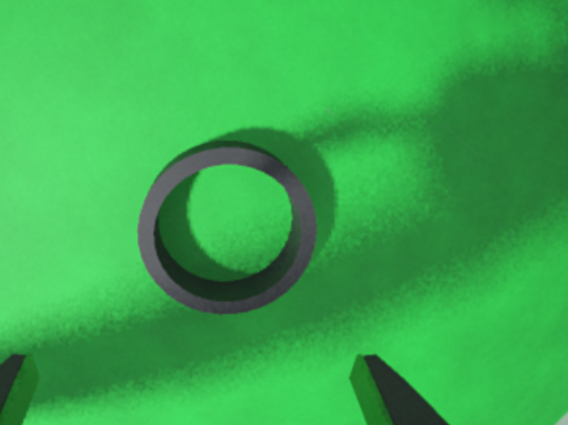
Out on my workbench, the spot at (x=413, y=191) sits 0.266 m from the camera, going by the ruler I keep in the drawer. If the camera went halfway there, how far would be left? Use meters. 0.133
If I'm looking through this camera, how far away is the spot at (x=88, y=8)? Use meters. 0.189
